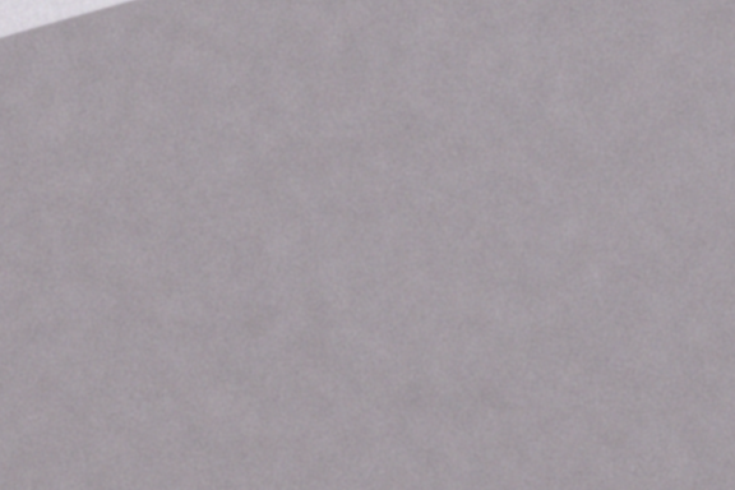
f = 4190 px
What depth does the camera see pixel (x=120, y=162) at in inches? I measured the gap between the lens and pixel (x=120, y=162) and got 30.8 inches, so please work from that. Relative to the camera, pixel (x=120, y=162) sits at a depth of 30.8 inches.
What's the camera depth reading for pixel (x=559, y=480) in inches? The z-distance from the camera to pixel (x=559, y=480) is 32.5 inches.
